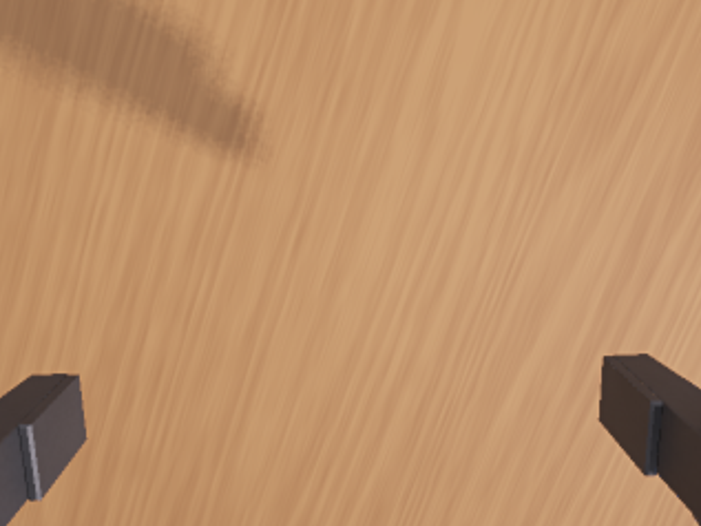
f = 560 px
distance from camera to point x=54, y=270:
18.7 centimetres
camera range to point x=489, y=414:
21.7 centimetres
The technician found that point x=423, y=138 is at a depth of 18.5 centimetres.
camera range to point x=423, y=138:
18.5 centimetres
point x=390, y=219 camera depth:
19.3 centimetres
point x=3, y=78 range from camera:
16.9 centimetres
